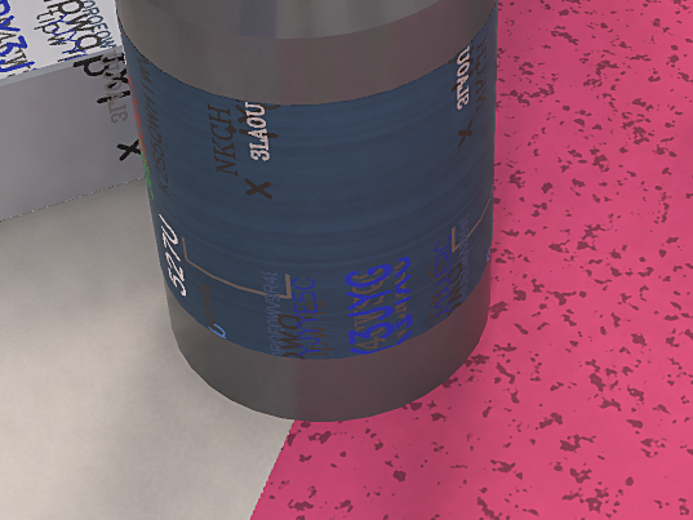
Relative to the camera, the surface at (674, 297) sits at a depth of 10.9 in.
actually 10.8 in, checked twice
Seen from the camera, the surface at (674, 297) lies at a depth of 10.8 in.
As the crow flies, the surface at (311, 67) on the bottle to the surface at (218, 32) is 0.5 in.
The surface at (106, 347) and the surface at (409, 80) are 3.2 in apart.
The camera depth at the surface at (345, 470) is 10 in.
